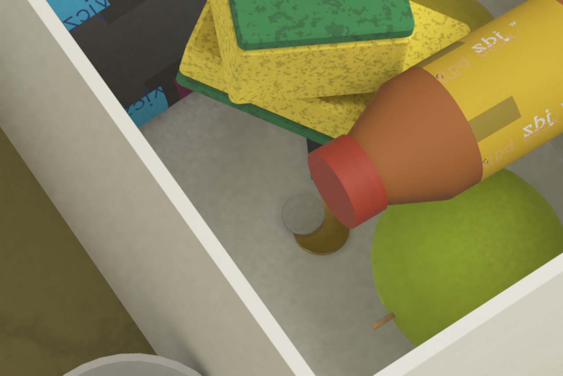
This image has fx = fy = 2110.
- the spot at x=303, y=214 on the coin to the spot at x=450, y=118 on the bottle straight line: 0.204 m
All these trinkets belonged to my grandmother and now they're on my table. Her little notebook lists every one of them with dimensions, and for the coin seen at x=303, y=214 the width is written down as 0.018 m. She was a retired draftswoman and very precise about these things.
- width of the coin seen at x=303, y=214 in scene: 0.018 m
